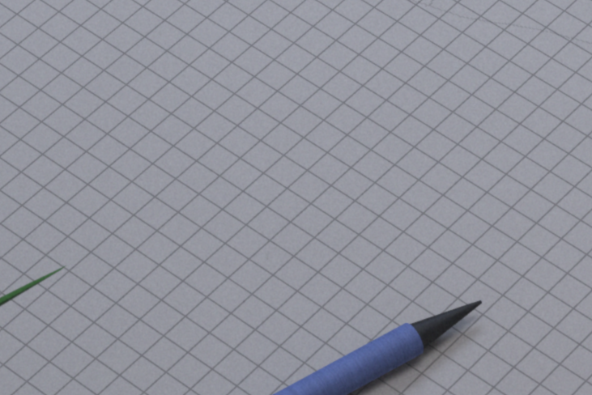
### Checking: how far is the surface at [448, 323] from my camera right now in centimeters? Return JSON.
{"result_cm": 107}

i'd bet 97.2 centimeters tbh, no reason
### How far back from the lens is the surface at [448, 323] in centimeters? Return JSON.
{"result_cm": 107}

